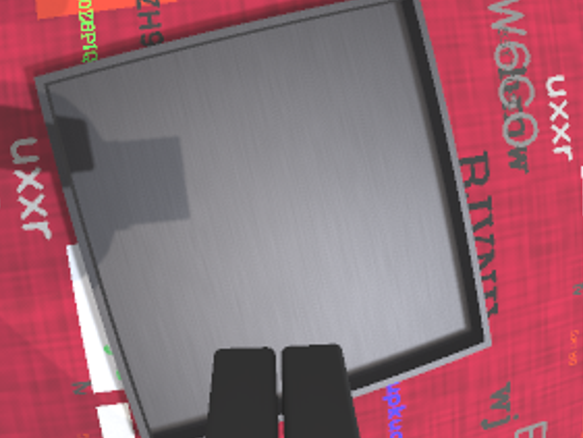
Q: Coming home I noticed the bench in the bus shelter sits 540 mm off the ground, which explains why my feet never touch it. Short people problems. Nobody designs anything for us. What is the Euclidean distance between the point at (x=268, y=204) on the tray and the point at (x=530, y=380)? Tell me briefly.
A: Roughly 124 mm.
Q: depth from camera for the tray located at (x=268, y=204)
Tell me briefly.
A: Roughly 199 mm.
